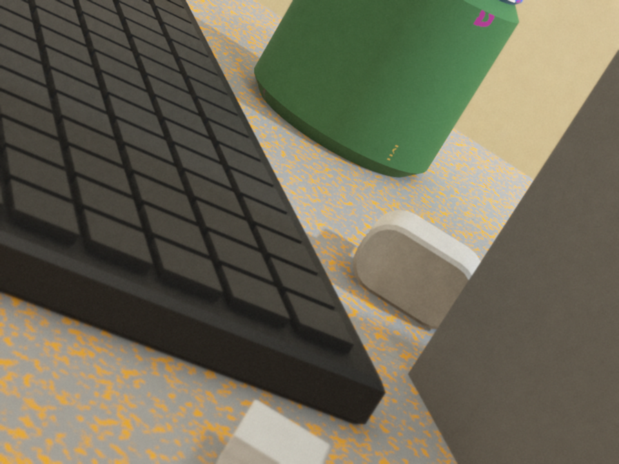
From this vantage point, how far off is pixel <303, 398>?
36.7 cm.
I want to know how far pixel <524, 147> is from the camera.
372.7 cm.
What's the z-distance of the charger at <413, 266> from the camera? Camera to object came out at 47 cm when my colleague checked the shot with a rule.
47 cm.
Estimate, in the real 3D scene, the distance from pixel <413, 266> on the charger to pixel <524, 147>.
333.3 cm.
